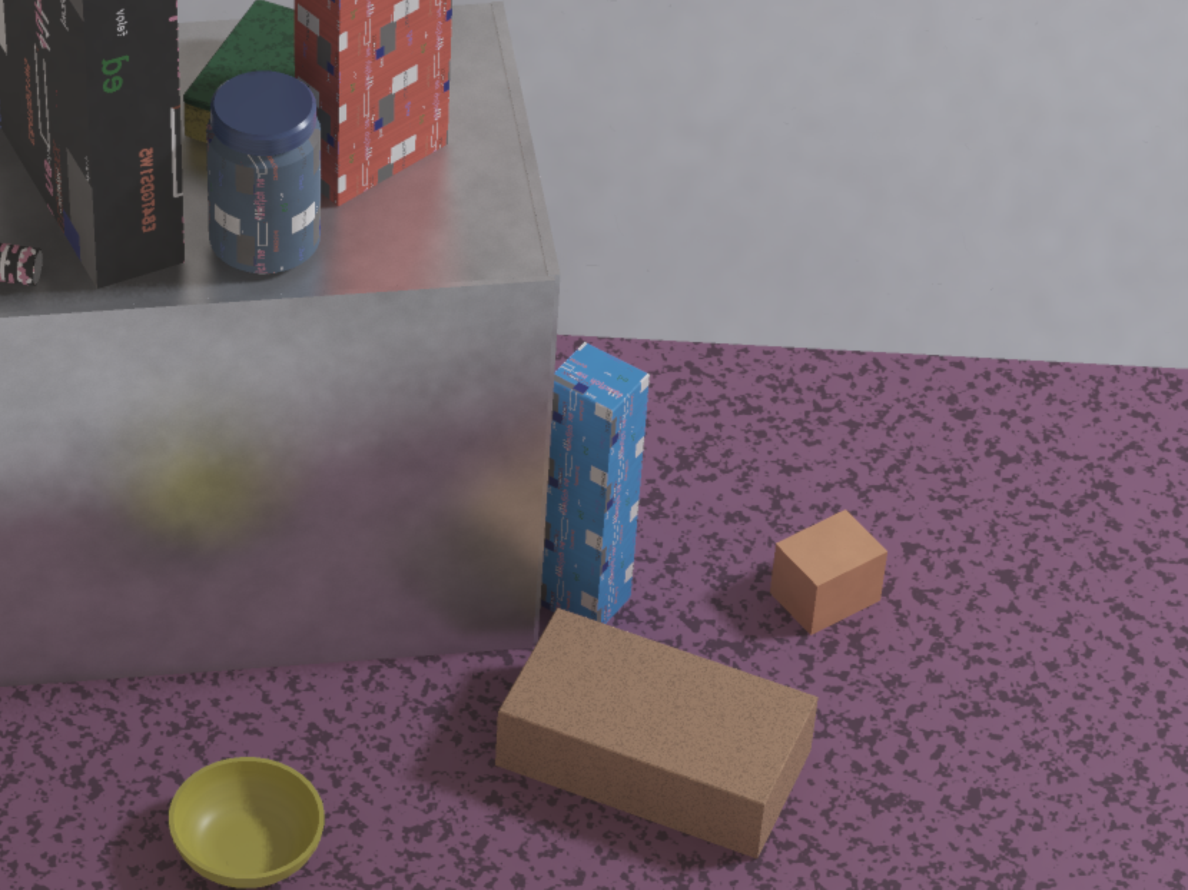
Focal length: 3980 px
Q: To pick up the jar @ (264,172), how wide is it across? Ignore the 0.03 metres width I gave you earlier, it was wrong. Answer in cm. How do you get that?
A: Depth ≈ 215.5 cm
Edge pixels: (208, 171), (319, 171)
Size in the image = 319 - 208 = 111 px
Actual size = depth · size in the image / focal length = 215.5 · 111 / 3980 = 6.0 cm
